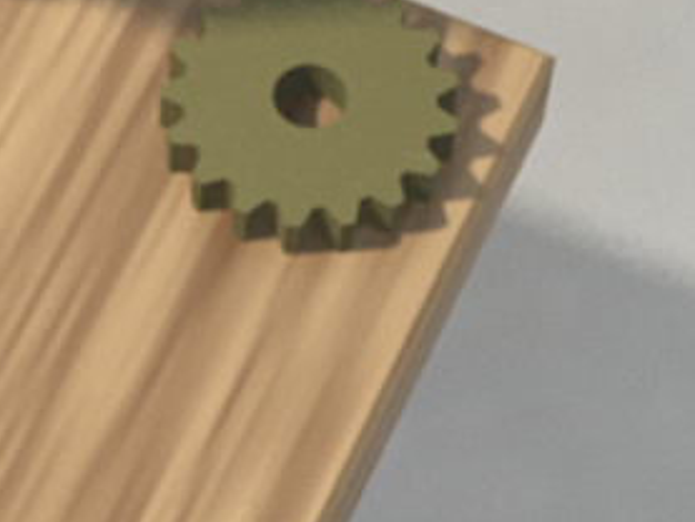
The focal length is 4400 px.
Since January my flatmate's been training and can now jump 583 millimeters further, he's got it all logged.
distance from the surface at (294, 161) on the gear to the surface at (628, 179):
736 millimeters
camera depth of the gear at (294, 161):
862 millimeters
